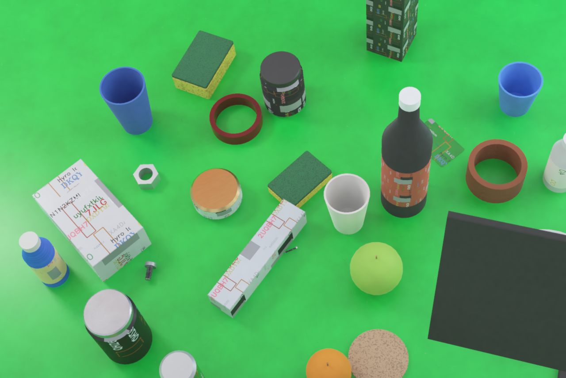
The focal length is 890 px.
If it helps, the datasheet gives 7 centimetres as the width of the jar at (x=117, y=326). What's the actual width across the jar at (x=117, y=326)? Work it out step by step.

True span = 7.0 cm (as stated)
No estimate is needed, so the answer is 7.0 cm.
